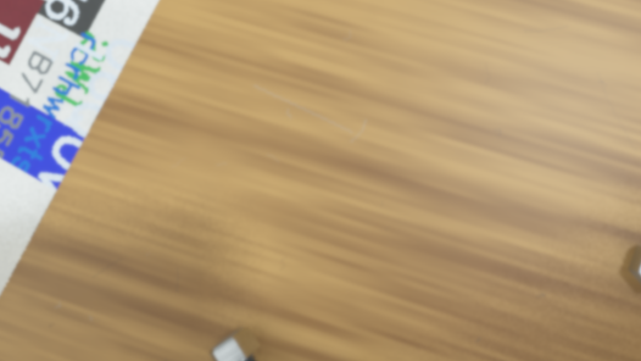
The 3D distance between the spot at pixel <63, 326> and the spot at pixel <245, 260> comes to 5 cm.
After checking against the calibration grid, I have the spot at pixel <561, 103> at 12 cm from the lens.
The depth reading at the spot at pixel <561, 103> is 12 cm.
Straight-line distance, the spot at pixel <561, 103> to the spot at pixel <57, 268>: 12 cm.
